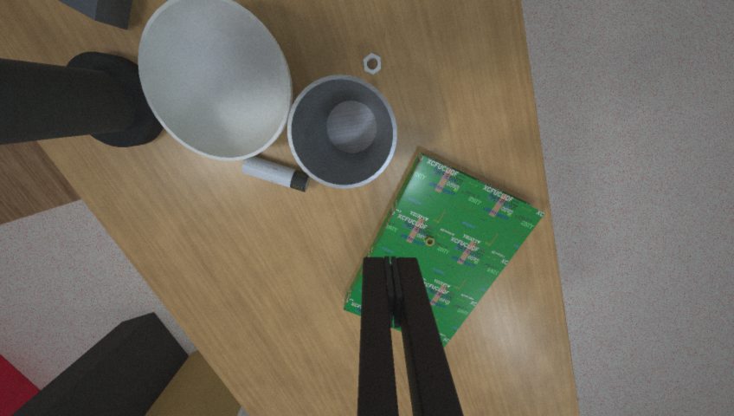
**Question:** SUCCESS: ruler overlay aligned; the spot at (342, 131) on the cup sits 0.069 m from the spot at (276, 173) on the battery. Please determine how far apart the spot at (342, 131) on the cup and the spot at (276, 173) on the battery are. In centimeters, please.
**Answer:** 6.9 centimetres

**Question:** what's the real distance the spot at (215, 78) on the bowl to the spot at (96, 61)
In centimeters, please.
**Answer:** 8.7 centimetres

